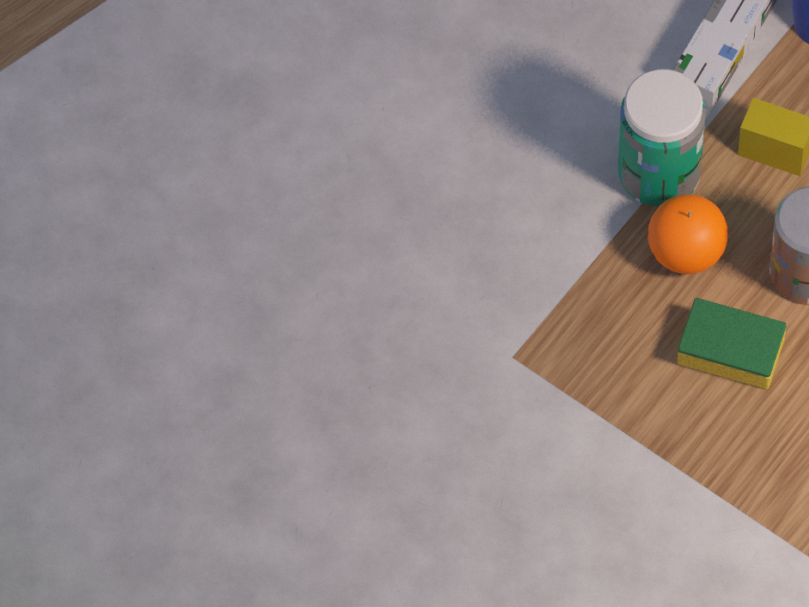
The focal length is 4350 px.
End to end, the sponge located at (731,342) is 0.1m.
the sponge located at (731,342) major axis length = 0.1m
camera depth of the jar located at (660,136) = 4.4m
